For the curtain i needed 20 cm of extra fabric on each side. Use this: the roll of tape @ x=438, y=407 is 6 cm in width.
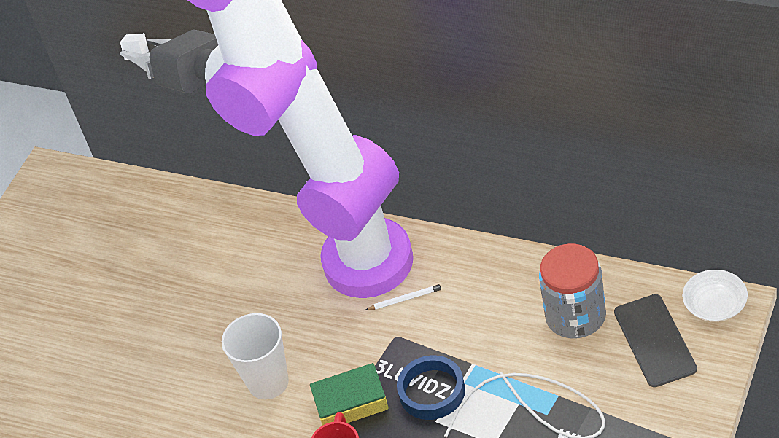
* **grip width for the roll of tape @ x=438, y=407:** 6 cm
